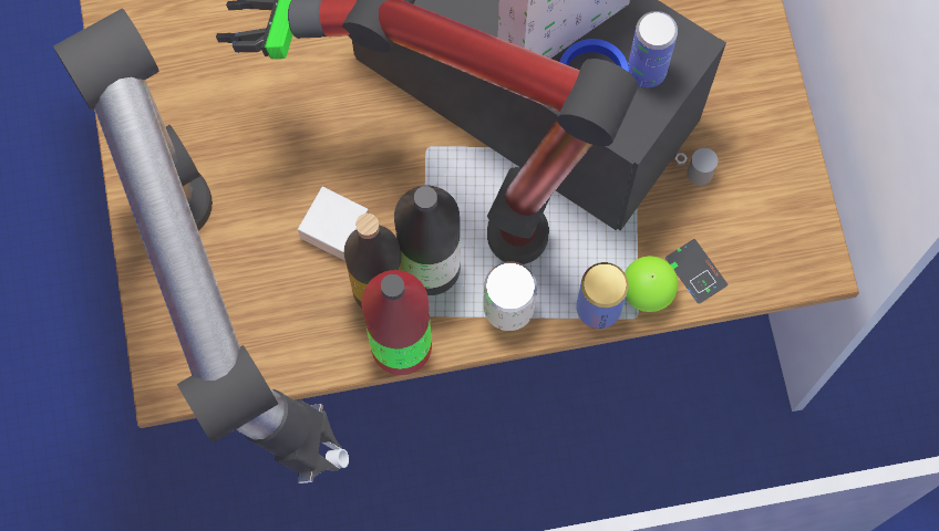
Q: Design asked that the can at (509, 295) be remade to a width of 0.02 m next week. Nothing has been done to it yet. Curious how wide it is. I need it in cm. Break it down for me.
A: Depth ≈ 243.9 cm
Opposite edges: (484, 294), (535, 297)
Apparent size = √((535 − 484)² + (297 − 294)²) = 51 px
Focal length ≈ 1760 px
Real size = depth × apparent size ÷ focal length = 243.9 × 51 ÷ 1760 = 7.1 cm
